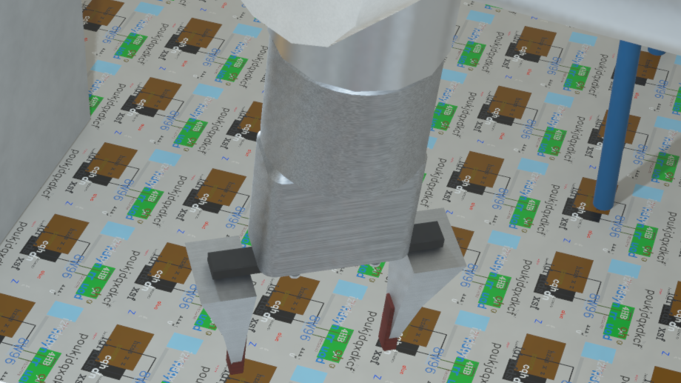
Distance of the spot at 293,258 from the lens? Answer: around 70.3 centimeters
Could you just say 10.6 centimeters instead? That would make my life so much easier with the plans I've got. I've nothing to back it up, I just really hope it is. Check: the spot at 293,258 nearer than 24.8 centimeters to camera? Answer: nope
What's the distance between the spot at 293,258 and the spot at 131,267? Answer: around 160.1 centimeters
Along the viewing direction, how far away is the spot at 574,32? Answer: around 271.2 centimeters
